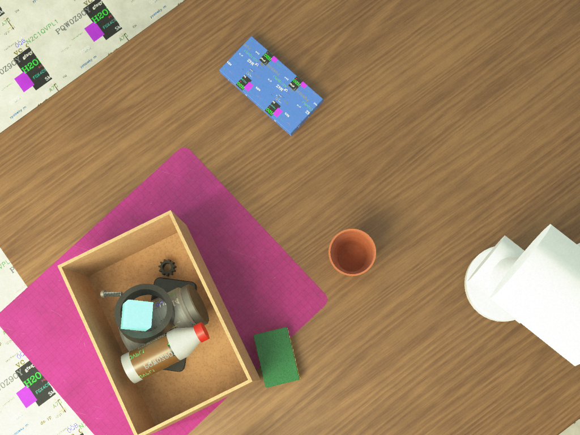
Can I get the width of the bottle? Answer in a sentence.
Width-wise, the bottle comes in at 0.05 meters.
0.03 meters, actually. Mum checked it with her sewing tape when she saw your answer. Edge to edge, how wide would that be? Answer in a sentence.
The width across the bottle works out to 0.03 meters.
